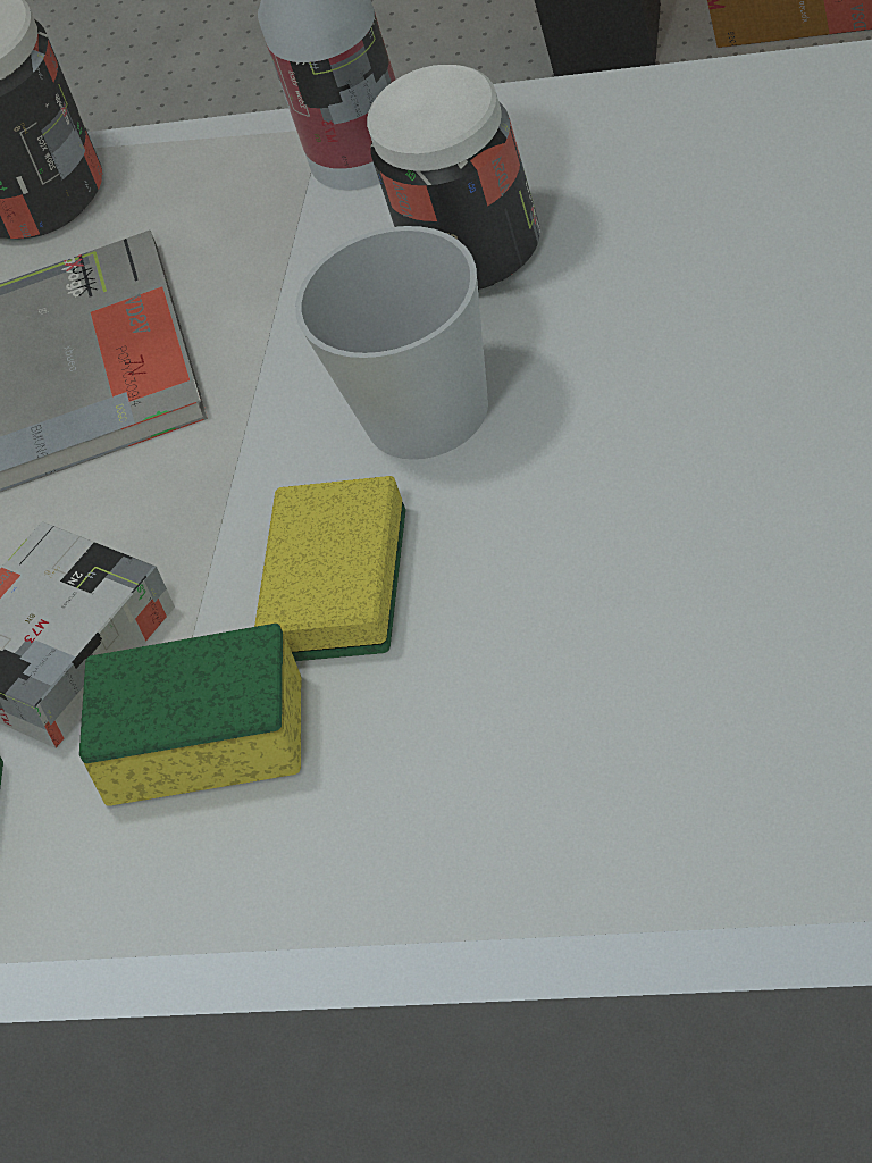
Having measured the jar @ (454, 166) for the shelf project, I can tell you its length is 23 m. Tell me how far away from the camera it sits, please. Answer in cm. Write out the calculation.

23 m can't be right, so I'll go by the picture.
True size ~ 11.2 cm
Opposite edges: (417, 69), (489, 285)
Apparent size = sqrt((489 - 417)**2 + (285 - 69)**2) = 228 px
Focal length ~ 3040 px
Depth = focal length * true size / apparent size = 3040 * 11.2 / 228 = 149.3 cm
